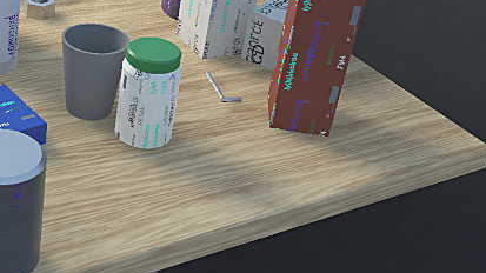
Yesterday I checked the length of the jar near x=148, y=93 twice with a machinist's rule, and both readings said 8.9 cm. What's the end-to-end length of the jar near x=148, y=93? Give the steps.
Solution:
Real span = 8.9 cm (from the question)
There's nothing to calculate: the length is 8.9 cm.
